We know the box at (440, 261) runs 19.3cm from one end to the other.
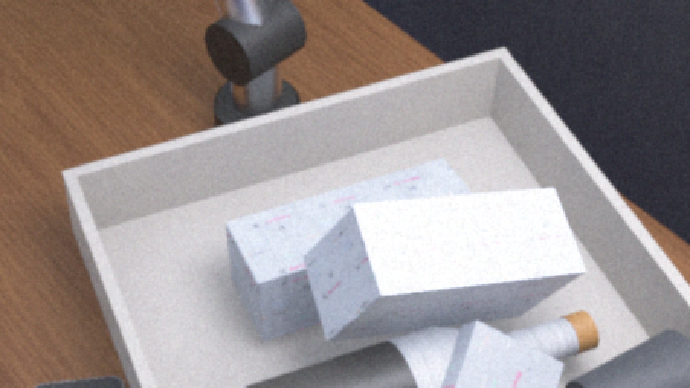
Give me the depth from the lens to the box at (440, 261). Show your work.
True size = 19.3 cm, as given
Edge pixels: (309, 277), (574, 242)
Size in pixels = √((574 - 309)² + (277 - 242)²) = 267 px
Focal length ≈ 1250 px
Distance from the camera = focal length · true size / size in pixels = 1250 · 19.3 / 267 = 90.4 cm
